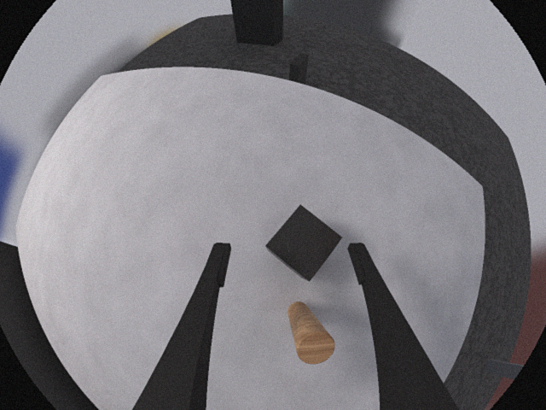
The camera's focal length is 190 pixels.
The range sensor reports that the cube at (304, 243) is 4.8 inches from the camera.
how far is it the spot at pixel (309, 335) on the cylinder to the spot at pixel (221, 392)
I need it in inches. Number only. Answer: 5.9
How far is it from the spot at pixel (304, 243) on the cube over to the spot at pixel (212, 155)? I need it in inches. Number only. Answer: 5.4
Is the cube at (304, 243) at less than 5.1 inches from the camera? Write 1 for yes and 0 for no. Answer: 1
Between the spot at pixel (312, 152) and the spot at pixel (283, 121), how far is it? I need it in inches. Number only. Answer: 2.1
